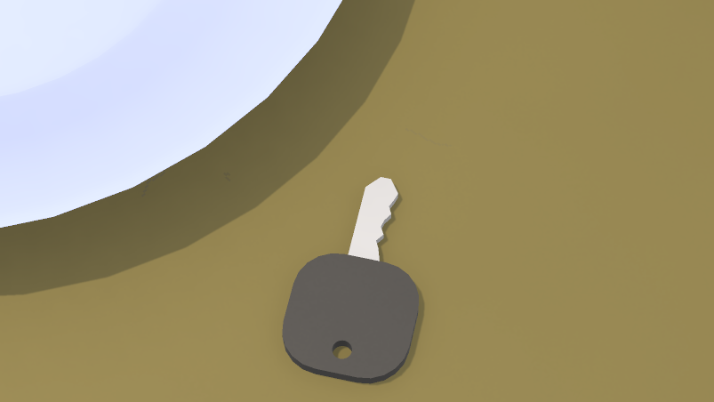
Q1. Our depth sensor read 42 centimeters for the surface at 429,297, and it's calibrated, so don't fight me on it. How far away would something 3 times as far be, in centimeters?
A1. 126 cm

